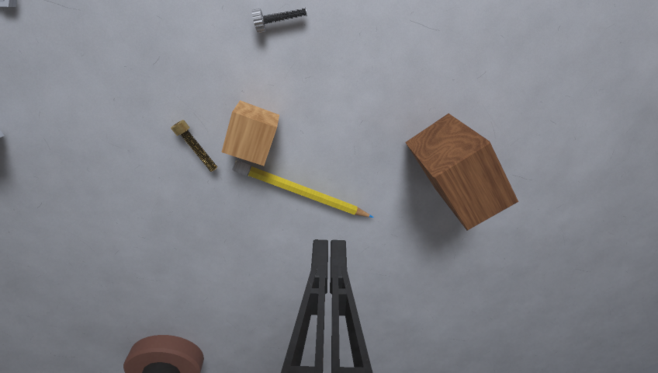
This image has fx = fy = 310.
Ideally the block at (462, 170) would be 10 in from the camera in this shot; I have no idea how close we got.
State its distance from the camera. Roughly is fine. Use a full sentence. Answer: The block at (462, 170) sits 9 in from the camera.
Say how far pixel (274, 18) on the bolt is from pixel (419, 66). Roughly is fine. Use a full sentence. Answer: The 3D distance between pixel (274, 18) on the bolt and pixel (419, 66) comes to 5 in.
